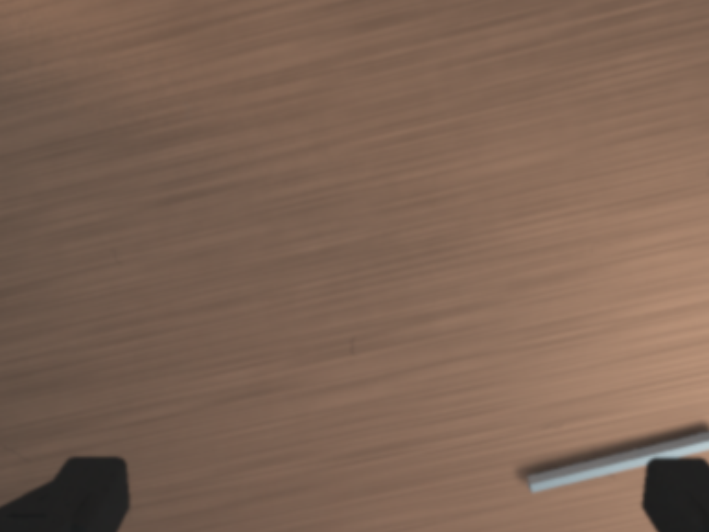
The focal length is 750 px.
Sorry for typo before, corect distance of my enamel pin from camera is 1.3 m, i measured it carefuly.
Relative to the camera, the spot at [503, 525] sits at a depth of 0.238 m.
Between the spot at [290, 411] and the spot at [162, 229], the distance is 0.066 m.
